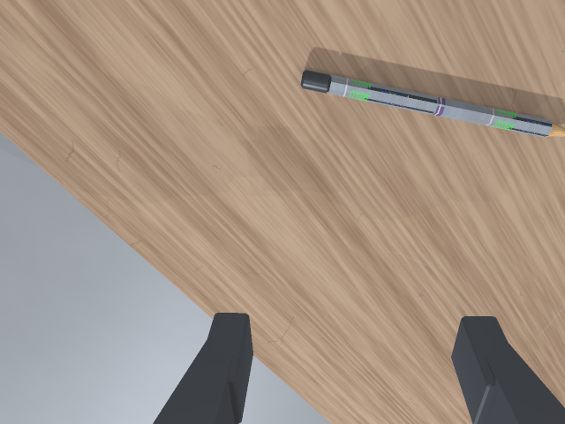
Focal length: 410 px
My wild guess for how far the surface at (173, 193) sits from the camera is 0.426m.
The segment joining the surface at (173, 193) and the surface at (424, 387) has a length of 0.191m.
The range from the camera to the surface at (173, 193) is 0.198m.
